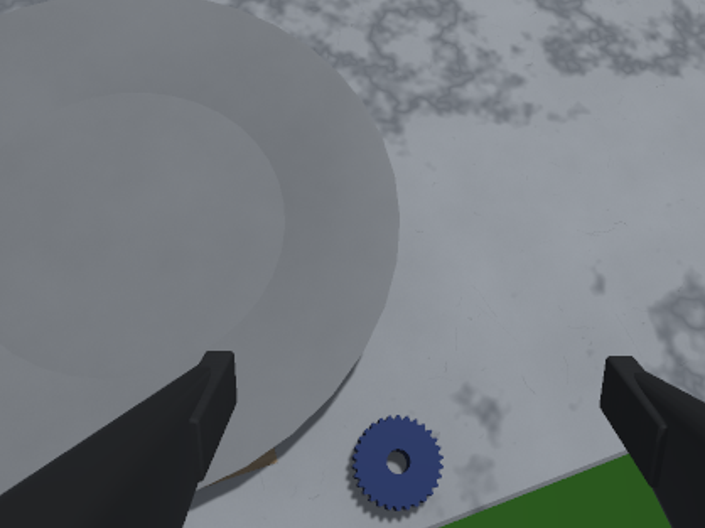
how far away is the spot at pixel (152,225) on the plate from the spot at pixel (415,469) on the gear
approximately 0.166 m

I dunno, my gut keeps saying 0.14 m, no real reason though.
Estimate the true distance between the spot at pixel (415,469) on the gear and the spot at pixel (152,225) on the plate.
approximately 0.166 m

